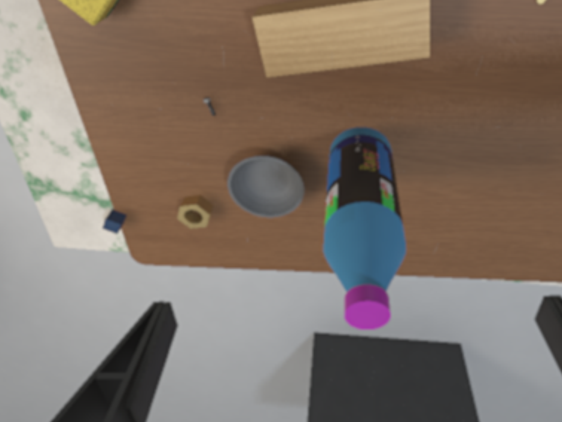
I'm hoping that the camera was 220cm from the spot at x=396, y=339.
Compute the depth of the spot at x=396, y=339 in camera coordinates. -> 163.8cm
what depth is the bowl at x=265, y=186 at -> 45.4cm
